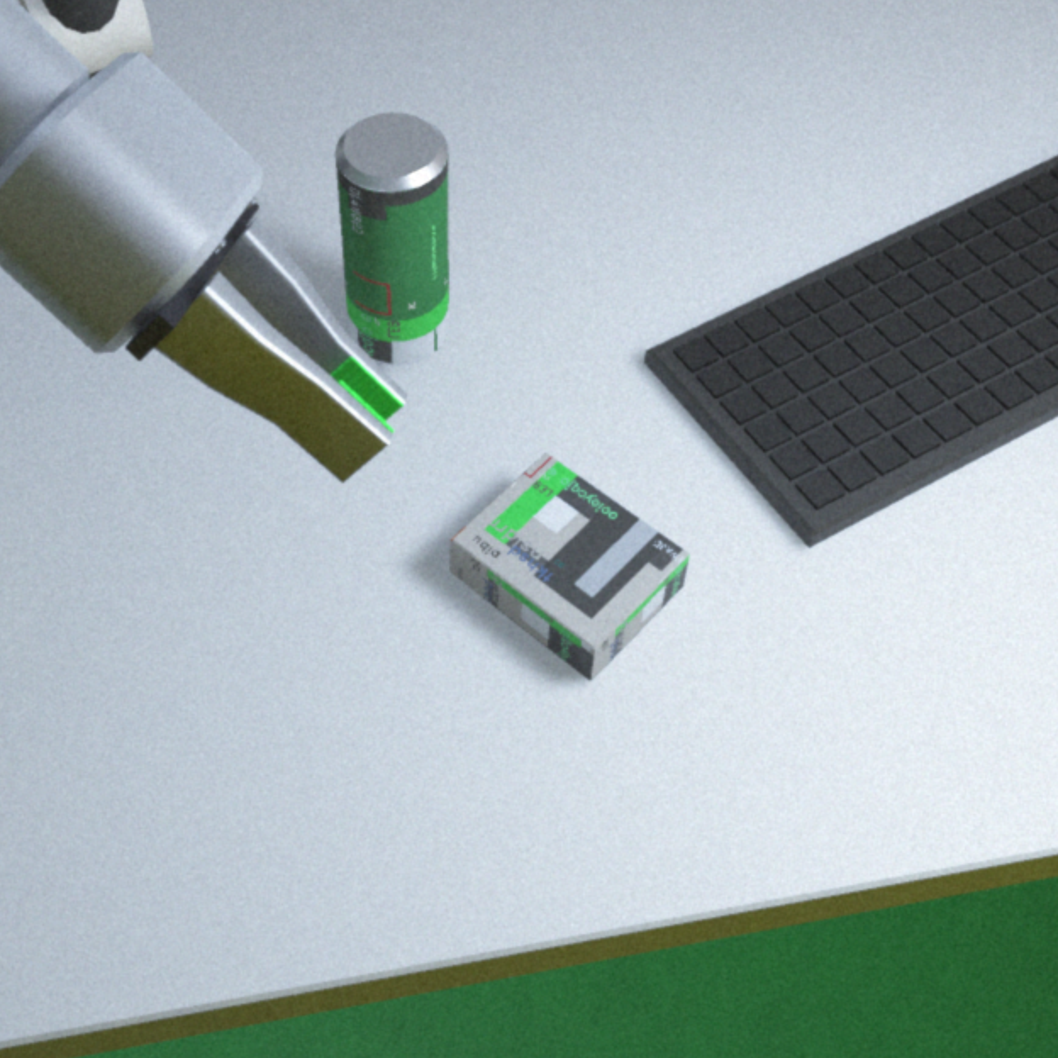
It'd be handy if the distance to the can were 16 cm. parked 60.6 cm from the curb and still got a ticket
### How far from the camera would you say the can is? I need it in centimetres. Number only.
76.7

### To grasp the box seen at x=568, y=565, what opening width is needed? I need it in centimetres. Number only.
8.7

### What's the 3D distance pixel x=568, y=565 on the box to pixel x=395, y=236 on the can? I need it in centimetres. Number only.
17.2

